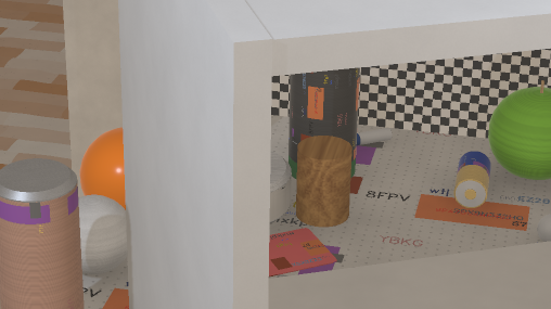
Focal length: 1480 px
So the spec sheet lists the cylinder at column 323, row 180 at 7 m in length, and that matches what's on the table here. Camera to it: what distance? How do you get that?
7 m can't be right, so I'll go by the picture.
Physical size ~ 7.0 cm
Edge pixels: (322, 227), (325, 136)
Apparent size = sqrt((325 - 322)**2 + (227 - 136)**2) = 91 px
Distance from the camera = focal length * physical size / apparent size = 1480 * 7.0 / 91 = 113.8 cm
